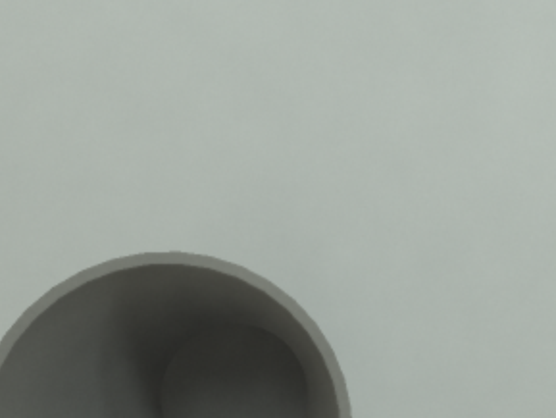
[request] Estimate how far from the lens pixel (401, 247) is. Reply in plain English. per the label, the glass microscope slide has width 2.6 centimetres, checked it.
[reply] I'd estimate 24.7 centimetres.
